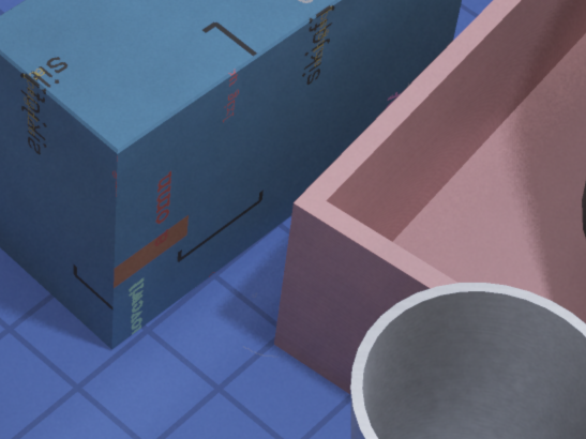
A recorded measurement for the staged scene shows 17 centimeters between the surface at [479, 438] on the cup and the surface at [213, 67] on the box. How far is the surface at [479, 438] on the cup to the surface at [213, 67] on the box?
17 centimeters.

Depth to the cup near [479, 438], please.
74.6 centimeters.

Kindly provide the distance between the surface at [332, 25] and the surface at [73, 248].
13.6 centimeters.

